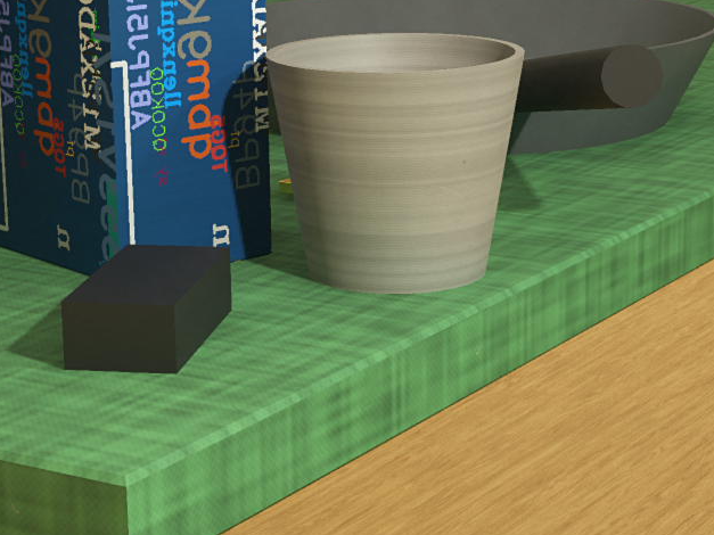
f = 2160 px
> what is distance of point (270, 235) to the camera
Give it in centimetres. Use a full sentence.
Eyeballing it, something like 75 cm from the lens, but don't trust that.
In camera coordinates, point (270, 235) has a depth of 76.5 cm.
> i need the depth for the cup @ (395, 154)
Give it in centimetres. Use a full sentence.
In camera coordinates, the cup @ (395, 154) has a depth of 69.3 cm.
